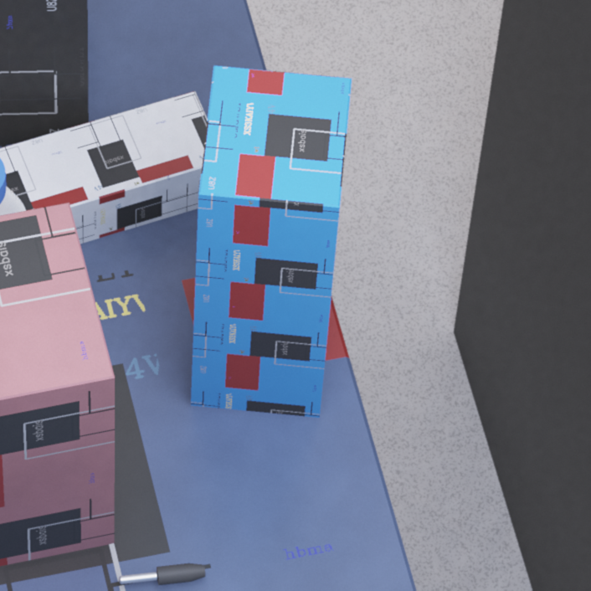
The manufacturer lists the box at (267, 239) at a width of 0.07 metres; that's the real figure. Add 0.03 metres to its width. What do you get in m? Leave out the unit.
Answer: 0.1
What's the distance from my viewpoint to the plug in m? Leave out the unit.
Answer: 2.01
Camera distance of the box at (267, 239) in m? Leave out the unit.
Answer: 1.93
